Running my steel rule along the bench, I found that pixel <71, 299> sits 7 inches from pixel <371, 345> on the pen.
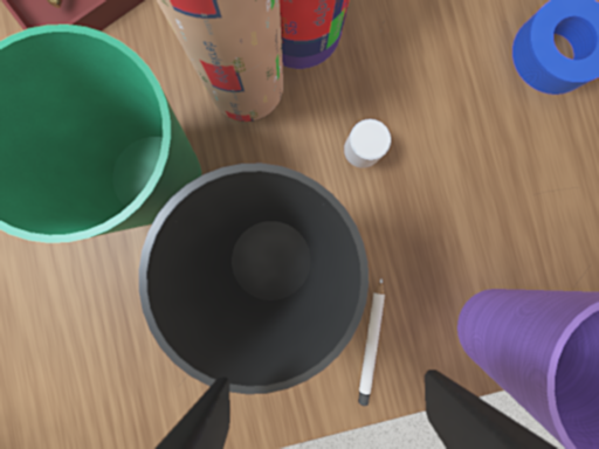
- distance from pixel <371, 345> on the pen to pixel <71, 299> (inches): 7
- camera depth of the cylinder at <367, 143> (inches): 7
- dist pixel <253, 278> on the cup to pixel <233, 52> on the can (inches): 5
